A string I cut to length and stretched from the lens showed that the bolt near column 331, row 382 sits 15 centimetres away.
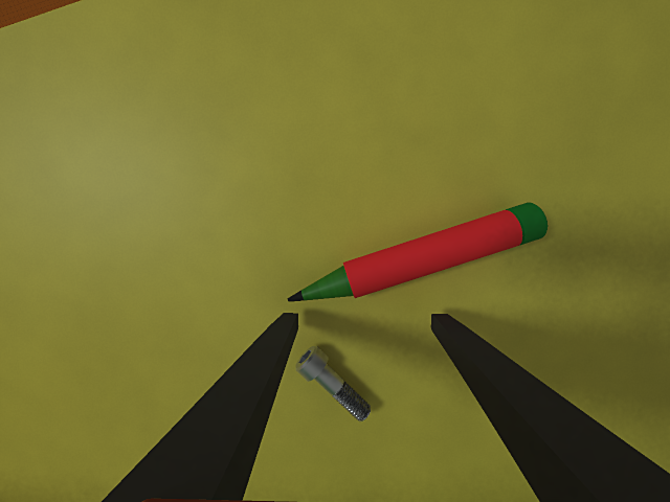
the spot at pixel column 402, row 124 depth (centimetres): 14.6
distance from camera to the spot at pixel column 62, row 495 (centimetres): 17.1
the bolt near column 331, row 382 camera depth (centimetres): 15
